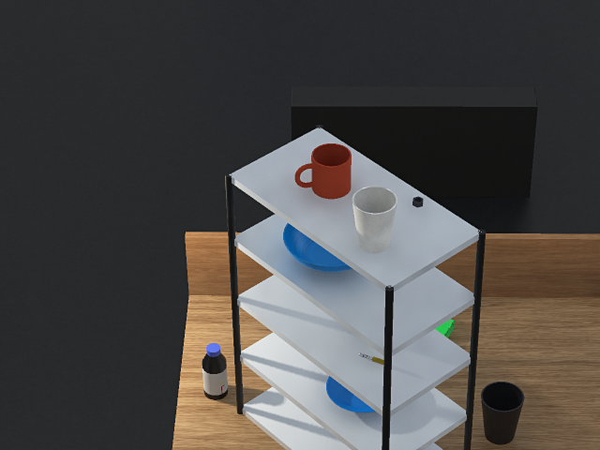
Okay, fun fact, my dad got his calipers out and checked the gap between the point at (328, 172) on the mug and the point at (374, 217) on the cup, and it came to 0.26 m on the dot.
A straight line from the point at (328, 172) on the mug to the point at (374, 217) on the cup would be 0.26 m long.
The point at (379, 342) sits 4.34 m from the camera.
